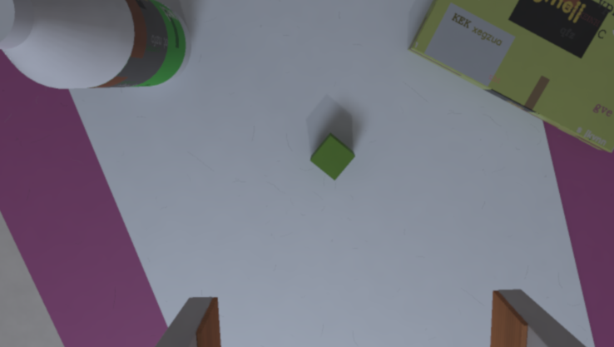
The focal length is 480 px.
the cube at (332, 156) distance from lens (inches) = 15
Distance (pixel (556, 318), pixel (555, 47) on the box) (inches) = 9
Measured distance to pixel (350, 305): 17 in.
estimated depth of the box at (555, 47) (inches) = 14
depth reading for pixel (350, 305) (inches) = 17
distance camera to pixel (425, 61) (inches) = 15
